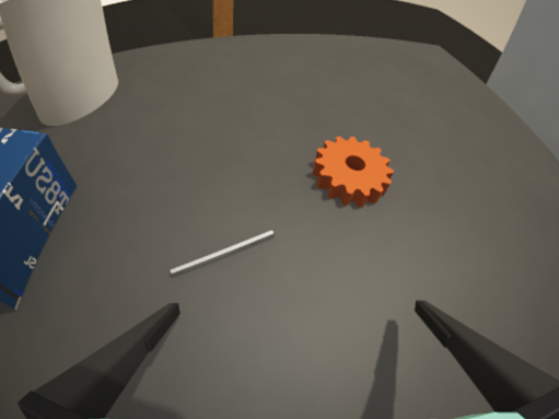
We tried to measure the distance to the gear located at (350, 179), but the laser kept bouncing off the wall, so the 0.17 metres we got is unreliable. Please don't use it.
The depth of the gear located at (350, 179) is 0.142 metres.
